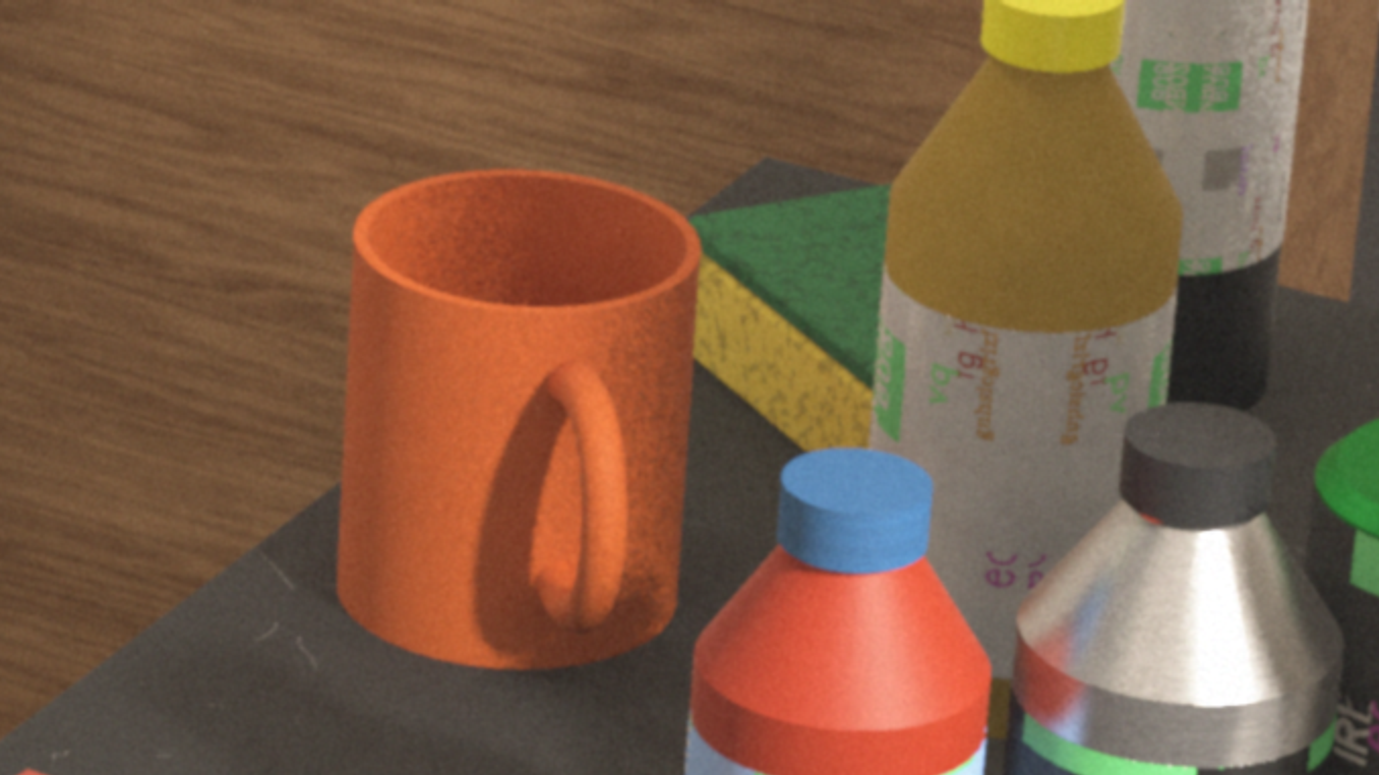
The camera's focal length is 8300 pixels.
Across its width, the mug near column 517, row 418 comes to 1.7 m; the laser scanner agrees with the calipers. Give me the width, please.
About 0.08 m, going by the photo. Is 1.7 m a typo?

